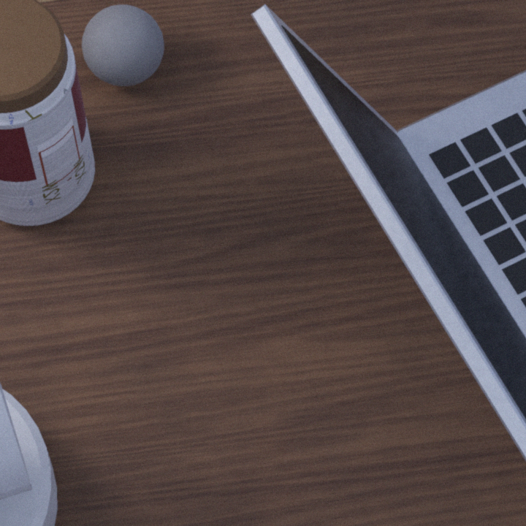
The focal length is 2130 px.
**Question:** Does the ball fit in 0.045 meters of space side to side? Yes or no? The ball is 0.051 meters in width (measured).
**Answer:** no

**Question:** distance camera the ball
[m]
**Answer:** 1.351

